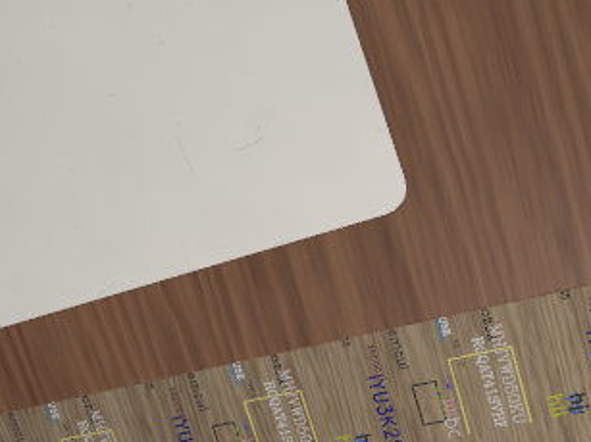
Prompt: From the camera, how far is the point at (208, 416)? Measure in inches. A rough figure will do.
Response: 56

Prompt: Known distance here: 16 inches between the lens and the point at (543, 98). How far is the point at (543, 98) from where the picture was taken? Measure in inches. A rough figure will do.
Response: 16

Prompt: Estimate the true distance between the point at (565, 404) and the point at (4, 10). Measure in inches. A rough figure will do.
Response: 46

